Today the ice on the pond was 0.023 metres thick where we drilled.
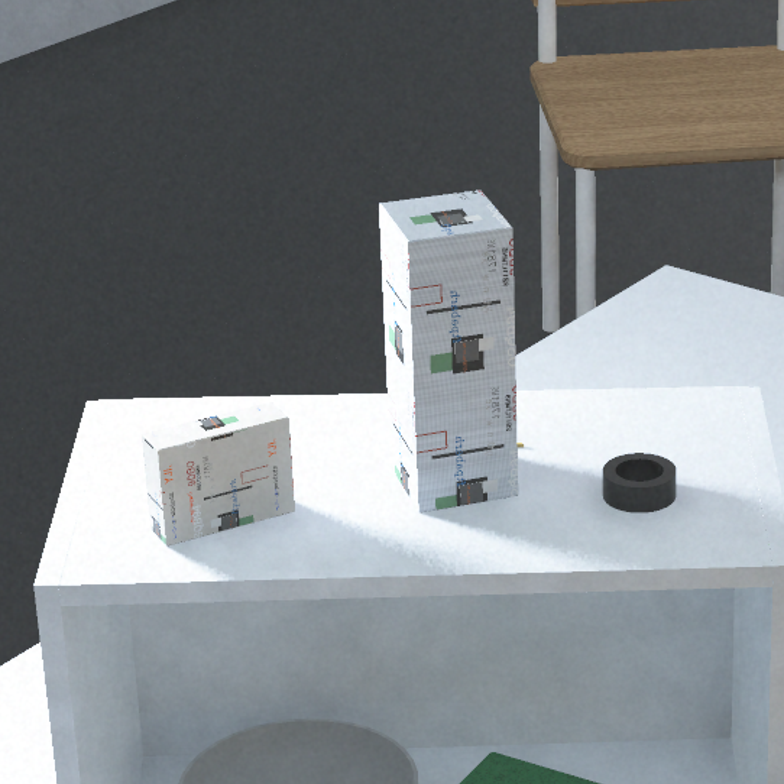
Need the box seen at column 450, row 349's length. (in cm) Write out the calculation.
Depth ~ 175.0 cm
Edge pixels: (444, 196), (459, 505)
Span in pixels = sqrt((459 - 444)**2 + (505 - 196)**2) = 309 px
Focal length ~ 2690 px
Real span = depth * span in pixels / focal length = 175.0 * 309 / 2690 = 20.1 cm
